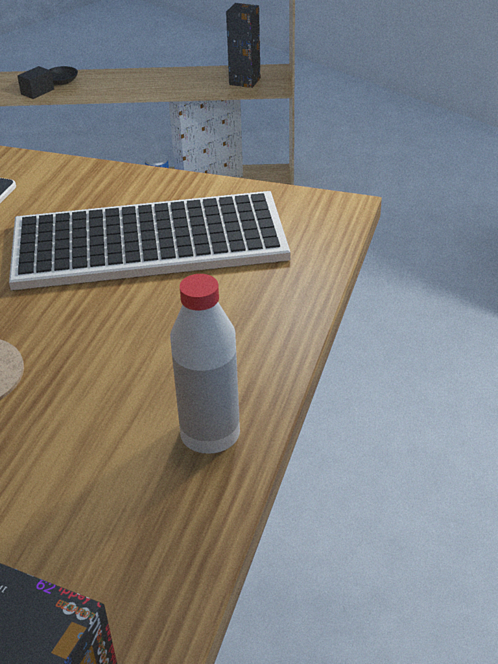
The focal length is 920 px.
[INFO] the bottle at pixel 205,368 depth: 0.724 m
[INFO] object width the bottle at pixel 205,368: 0.051 m
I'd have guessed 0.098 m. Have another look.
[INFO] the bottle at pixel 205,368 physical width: 0.051 m
